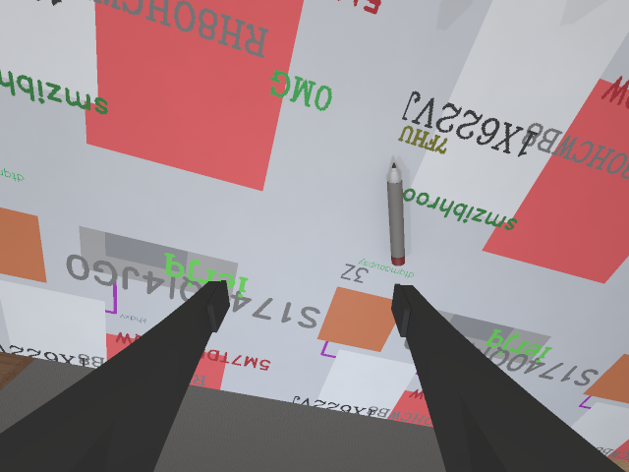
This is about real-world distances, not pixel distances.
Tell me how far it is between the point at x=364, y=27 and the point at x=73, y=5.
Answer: The direct distance between the point at x=364, y=27 and the point at x=73, y=5 works out to 20.2cm.
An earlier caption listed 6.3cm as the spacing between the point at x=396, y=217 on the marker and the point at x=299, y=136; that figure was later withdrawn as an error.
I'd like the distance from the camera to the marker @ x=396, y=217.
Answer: The marker @ x=396, y=217 has a depth from the camera of 24.6cm.
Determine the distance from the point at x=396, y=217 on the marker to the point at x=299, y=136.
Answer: The distance from the point at x=396, y=217 on the marker to the point at x=299, y=136 is 11cm.
